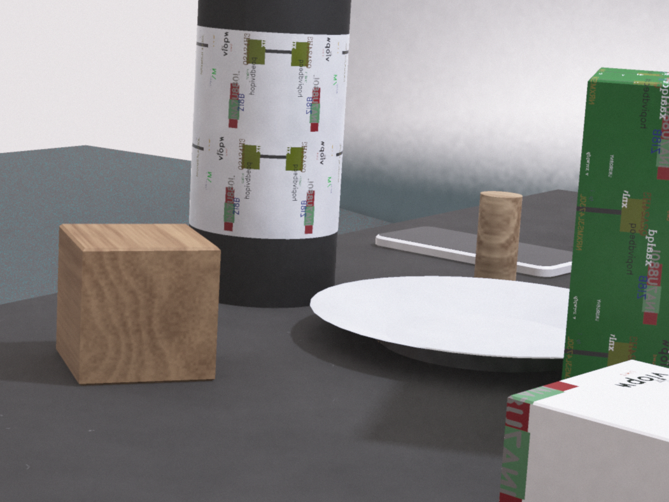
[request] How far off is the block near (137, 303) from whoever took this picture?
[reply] About 69.4cm
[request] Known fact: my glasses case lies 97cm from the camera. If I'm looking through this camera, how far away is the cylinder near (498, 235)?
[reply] About 92.2cm
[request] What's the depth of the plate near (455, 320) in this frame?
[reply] About 85cm
